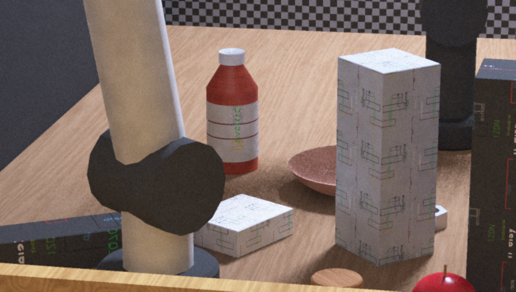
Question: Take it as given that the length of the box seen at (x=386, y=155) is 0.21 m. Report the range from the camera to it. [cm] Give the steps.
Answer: True size: about 21.0 cm (given)
Endpoints: (386, 265), (389, 49)
Size in the image = sqrt((389 - 386)^2 + (265 - 49)^2) = 216 px
Focal length: about 1470 px
Distance from the camera = focal length * true size / size in the image = 1470 * 21.0 / 216 = 142.9 cm
